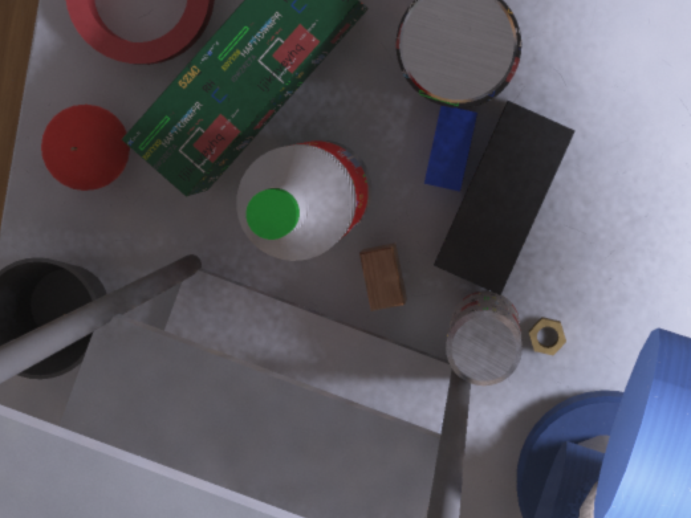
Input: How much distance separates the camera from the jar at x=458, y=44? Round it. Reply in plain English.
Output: 1.16 metres, roughly.
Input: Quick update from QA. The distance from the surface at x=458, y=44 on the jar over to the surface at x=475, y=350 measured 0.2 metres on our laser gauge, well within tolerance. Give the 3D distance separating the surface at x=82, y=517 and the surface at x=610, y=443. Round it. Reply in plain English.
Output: Straight line: 0.28 metres.
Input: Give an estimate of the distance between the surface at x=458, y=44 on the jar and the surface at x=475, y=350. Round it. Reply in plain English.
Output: It comes to 0.2 metres.
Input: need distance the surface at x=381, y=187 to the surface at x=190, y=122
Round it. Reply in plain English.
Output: Straight line: 0.16 metres.
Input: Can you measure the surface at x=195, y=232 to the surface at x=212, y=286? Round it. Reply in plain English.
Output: 0.04 metres
